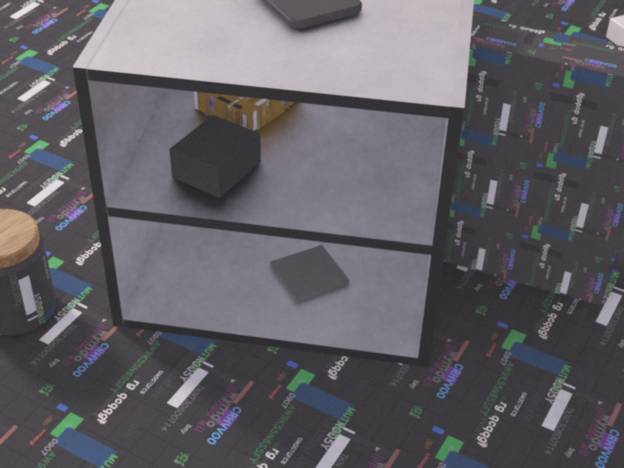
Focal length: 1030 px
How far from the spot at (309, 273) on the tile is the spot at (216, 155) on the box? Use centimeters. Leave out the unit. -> 20.1
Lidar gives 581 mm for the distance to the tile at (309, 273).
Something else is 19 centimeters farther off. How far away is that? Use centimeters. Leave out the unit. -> 77.1
